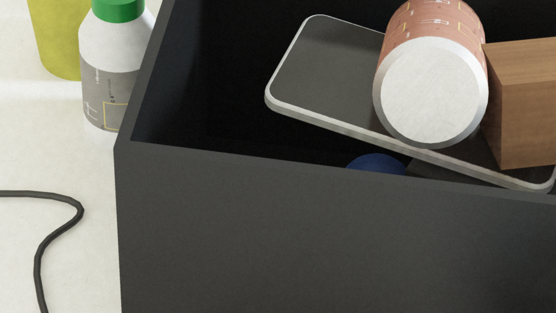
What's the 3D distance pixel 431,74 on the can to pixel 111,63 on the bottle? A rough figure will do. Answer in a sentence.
Pixel 431,74 on the can and pixel 111,63 on the bottle are 24 centimetres apart.
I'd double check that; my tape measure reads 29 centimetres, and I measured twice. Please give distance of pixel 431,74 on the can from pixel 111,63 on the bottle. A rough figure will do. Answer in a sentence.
Measured point to point, pixel 431,74 on the can and pixel 111,63 on the bottle are 29 centimetres apart.
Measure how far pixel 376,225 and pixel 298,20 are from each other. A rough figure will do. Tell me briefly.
The Euclidean distance from pixel 376,225 to pixel 298,20 measures 25 centimetres.
